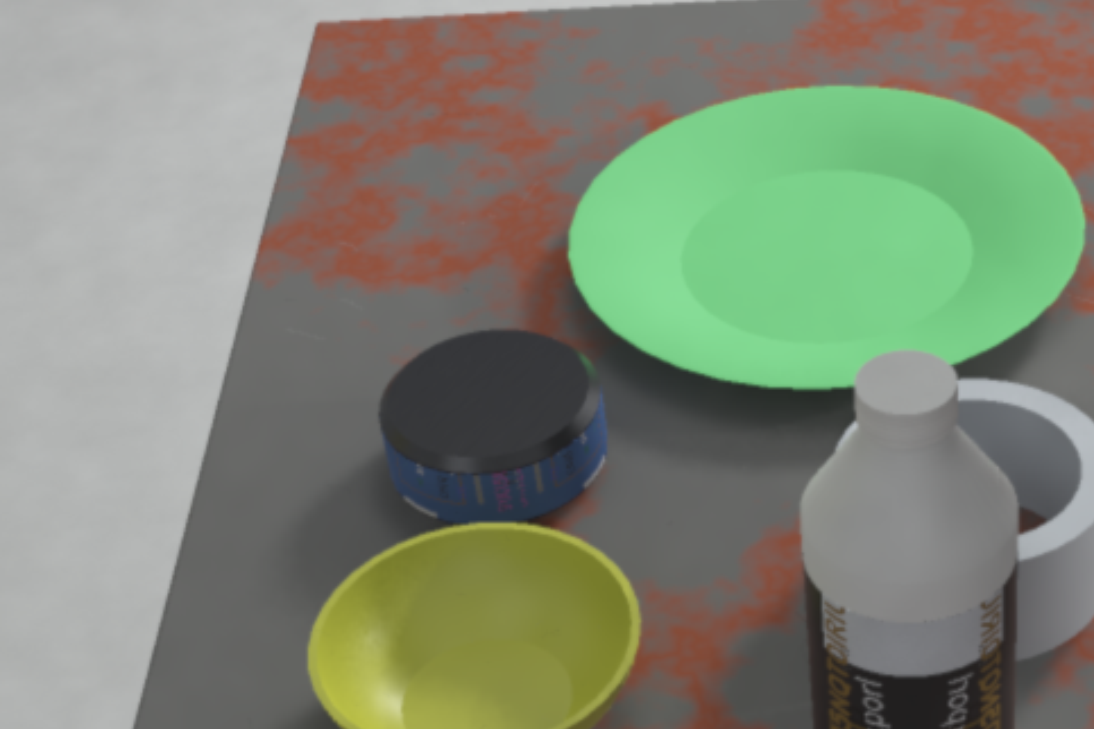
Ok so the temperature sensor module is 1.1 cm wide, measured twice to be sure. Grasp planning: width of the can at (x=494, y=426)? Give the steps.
Distance ≈ 91.3 cm
Opposite edges: (384, 441), (604, 413)
Span in the image = √((604 - 384)² + (441 - 413)²) = 222 px
Focal length ≈ 2430 px
True span = distance × span in the image / focal length = 91.3 × 222 / 2430 = 8.3 cm
